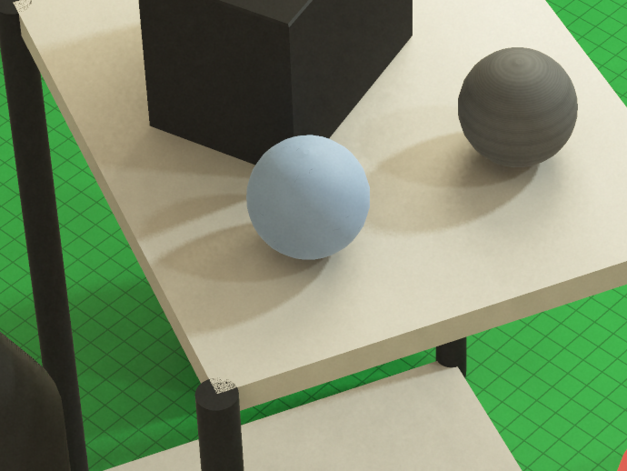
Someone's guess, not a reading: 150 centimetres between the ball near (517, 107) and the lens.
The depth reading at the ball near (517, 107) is 96 centimetres.
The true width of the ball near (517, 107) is 4 centimetres.
